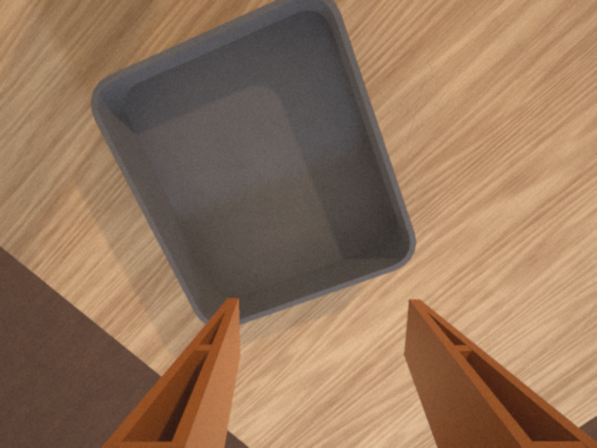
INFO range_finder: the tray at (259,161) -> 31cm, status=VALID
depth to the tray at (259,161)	31cm
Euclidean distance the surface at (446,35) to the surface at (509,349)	25.4cm
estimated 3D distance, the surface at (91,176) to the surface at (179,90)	9.6cm
